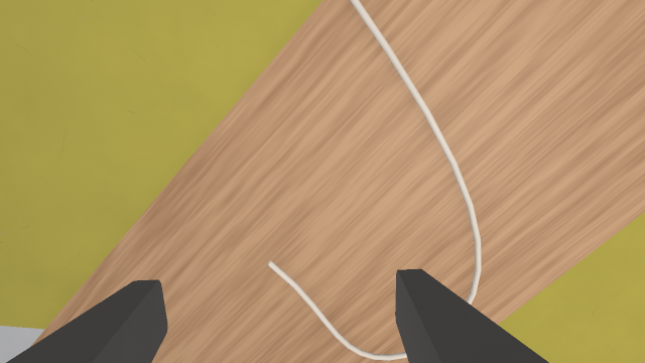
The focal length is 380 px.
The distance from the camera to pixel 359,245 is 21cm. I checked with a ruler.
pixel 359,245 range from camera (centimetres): 21
